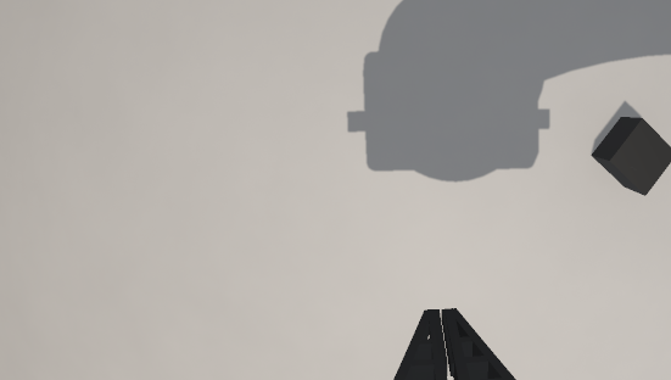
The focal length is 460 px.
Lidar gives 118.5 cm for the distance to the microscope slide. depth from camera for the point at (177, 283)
30.3 cm from the camera.
